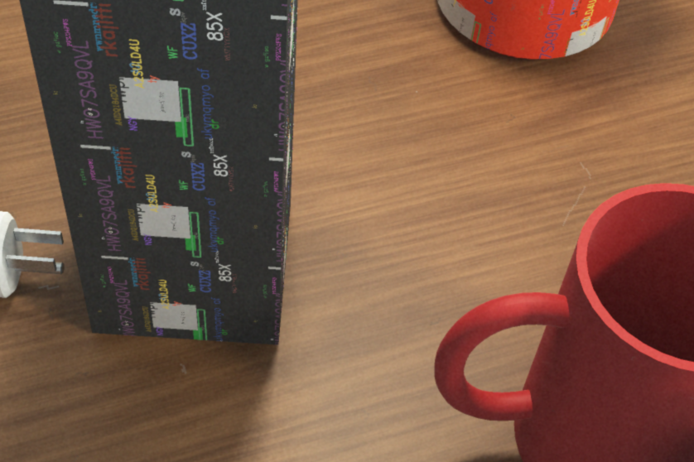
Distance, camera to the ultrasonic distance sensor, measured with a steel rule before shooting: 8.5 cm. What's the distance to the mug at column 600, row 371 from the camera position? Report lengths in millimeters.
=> about 338 mm
